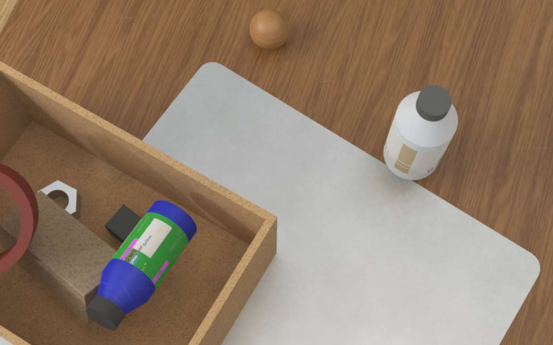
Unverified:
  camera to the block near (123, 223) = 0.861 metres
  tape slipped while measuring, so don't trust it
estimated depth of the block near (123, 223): 0.766 metres.
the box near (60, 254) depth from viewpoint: 0.705 metres.
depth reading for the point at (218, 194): 0.688 metres.
